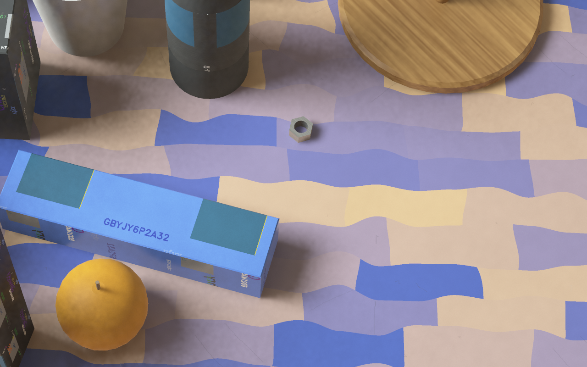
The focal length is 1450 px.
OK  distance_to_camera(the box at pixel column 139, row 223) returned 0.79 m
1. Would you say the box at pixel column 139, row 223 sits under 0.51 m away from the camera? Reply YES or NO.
NO
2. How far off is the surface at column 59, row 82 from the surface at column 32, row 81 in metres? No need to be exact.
0.02 m
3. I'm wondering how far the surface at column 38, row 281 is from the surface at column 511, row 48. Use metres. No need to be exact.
0.31 m
